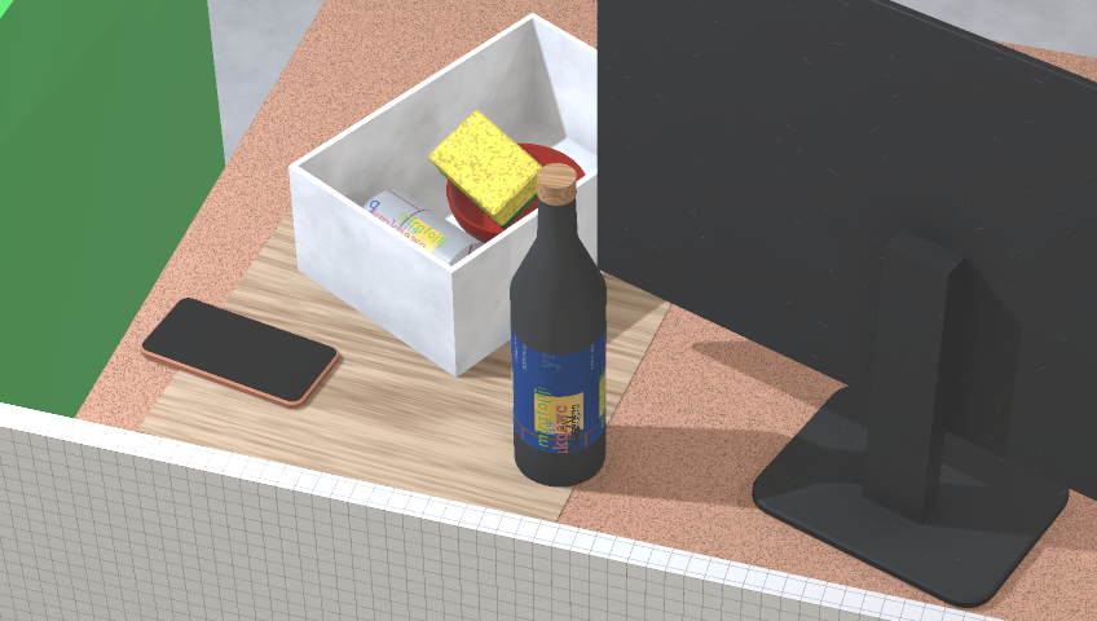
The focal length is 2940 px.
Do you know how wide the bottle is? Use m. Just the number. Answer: 0.07
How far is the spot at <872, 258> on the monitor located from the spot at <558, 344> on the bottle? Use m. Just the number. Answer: 0.25
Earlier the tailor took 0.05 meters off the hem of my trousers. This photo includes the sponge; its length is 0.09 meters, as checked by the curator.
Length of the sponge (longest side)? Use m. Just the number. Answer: 0.09
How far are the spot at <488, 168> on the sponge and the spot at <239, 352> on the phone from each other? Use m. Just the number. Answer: 0.25
